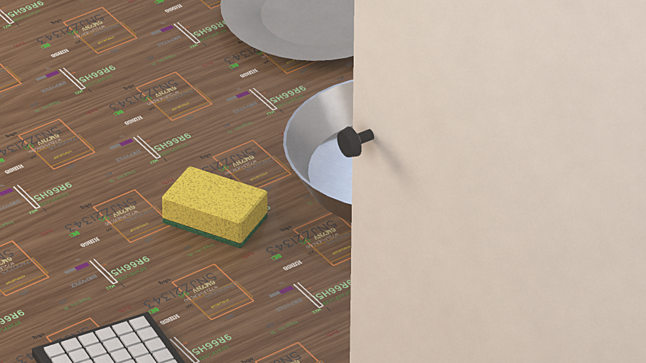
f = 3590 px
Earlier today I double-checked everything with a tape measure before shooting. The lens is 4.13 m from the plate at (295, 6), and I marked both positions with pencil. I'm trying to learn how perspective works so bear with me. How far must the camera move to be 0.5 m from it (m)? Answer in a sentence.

That would be 3.63 m.

